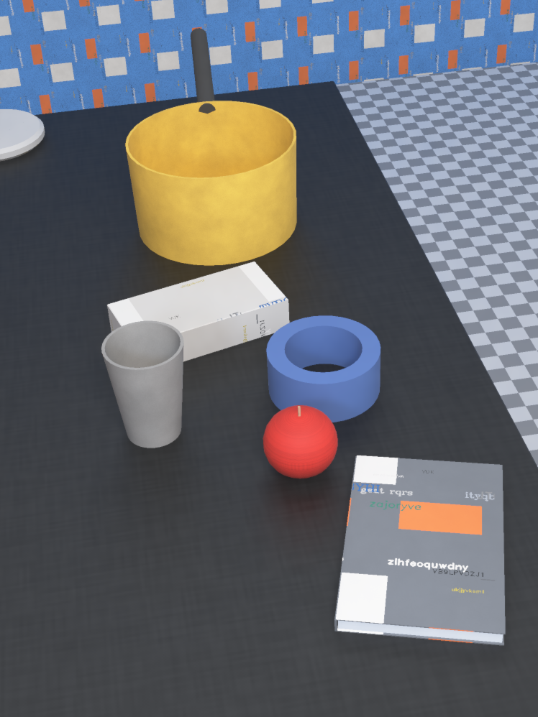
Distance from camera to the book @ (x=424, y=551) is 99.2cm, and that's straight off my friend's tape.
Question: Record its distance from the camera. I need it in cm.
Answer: 99.2cm

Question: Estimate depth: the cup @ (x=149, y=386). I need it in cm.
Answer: 107.8cm

